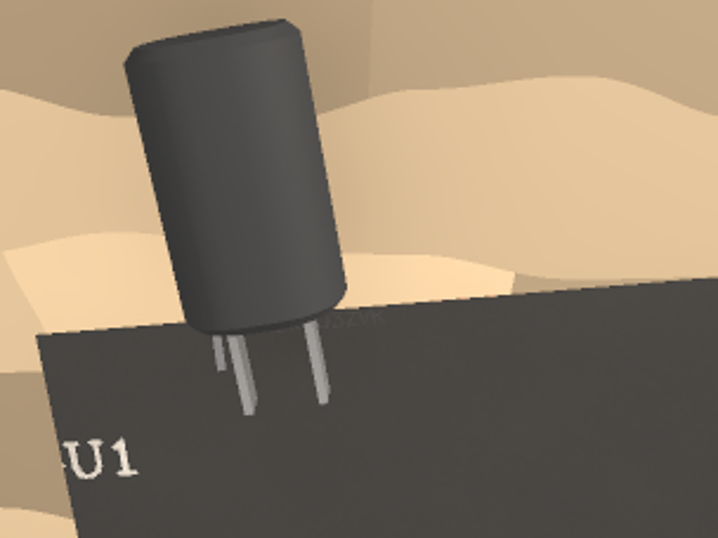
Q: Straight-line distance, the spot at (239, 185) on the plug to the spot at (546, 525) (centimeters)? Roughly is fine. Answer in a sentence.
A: The distance from the spot at (239, 185) on the plug to the spot at (546, 525) is 9 cm.
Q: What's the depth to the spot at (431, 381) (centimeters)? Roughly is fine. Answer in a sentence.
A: Along the camera's viewing axis, the spot at (431, 381) is 19 cm out.
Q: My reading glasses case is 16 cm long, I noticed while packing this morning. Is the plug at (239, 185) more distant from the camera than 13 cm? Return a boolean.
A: True
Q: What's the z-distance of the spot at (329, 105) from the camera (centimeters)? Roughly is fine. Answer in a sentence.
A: Along the camera's viewing axis, the spot at (329, 105) is 18 cm out.
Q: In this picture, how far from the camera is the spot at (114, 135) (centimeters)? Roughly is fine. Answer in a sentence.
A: The distance between the lens and the spot at (114, 135) is 18 cm.
